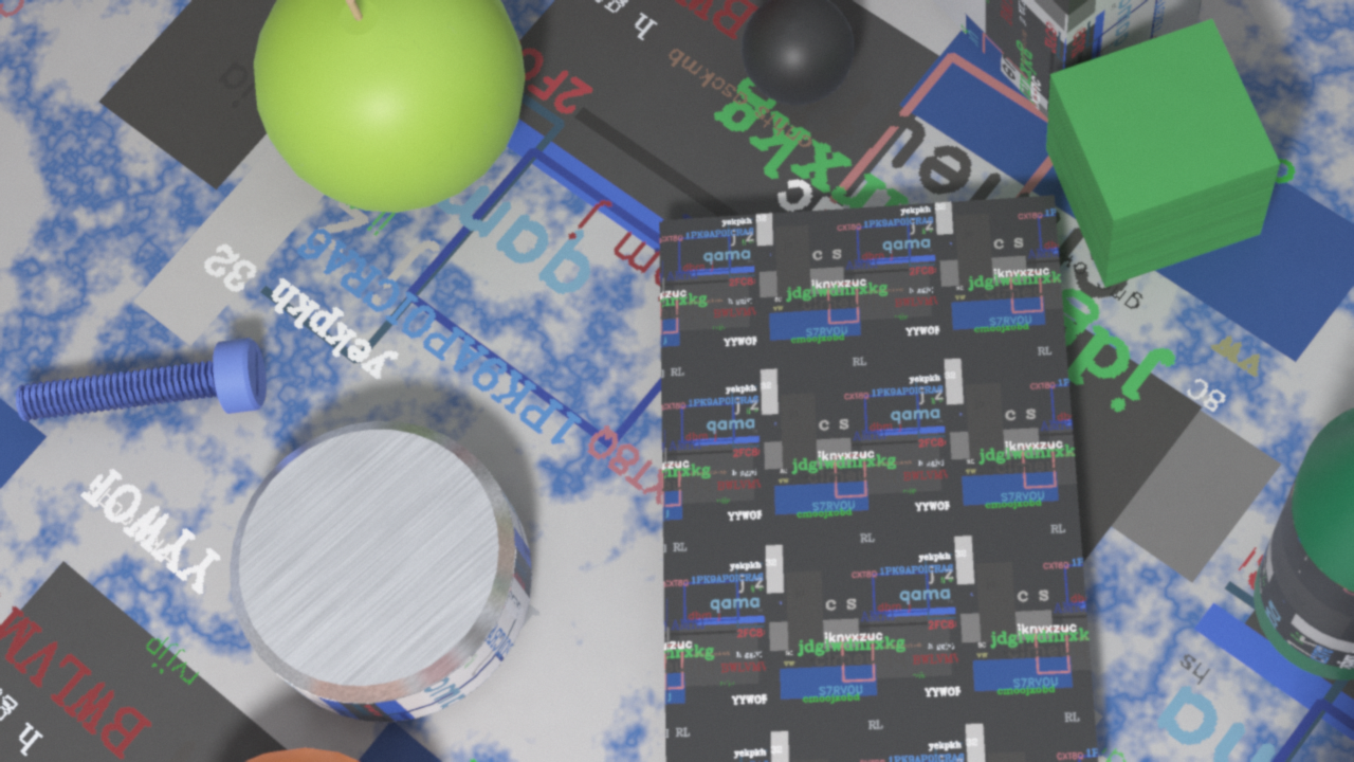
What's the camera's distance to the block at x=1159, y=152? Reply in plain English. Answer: The block at x=1159, y=152 is at a depth of 66.1 cm.
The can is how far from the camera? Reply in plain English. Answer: In camera coordinates, the can has a depth of 66.2 cm.
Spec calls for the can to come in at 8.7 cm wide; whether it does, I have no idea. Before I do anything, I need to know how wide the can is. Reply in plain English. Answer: The width of the can is 8.8 cm.
